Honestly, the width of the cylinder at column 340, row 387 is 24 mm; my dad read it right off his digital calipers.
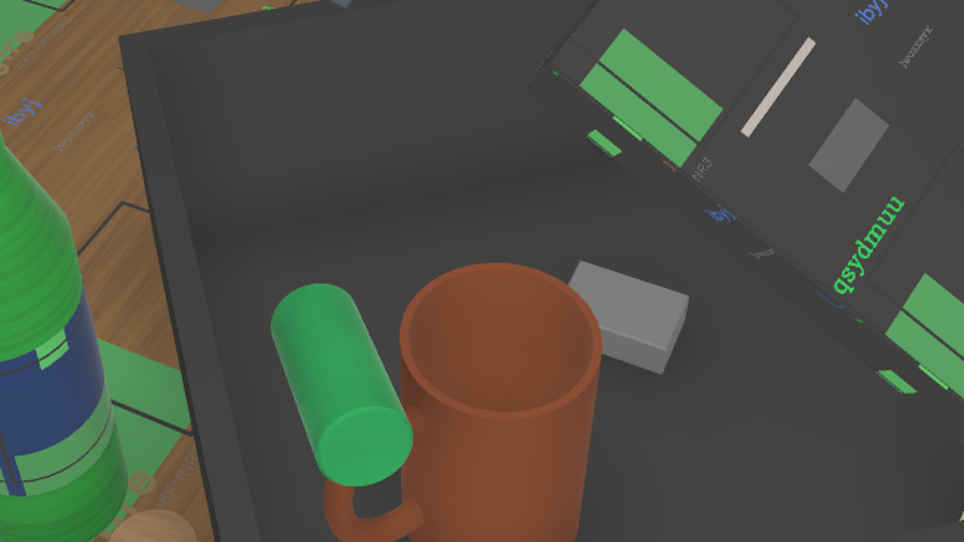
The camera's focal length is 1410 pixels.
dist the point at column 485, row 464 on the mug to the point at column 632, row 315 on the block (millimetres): 117
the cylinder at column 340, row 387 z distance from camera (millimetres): 352
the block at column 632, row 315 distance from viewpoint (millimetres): 471
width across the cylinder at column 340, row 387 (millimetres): 24
